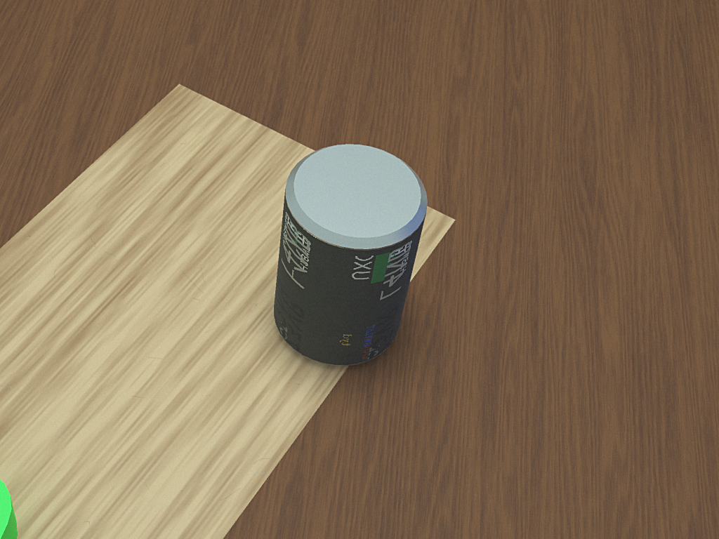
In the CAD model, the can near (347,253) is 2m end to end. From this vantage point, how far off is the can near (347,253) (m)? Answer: About 0.583m.
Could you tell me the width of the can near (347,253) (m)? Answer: The can near (347,253): about 0.072m.
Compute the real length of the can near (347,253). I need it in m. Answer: I think there's been a mix-up: it looks like 0.125m, not 2m.
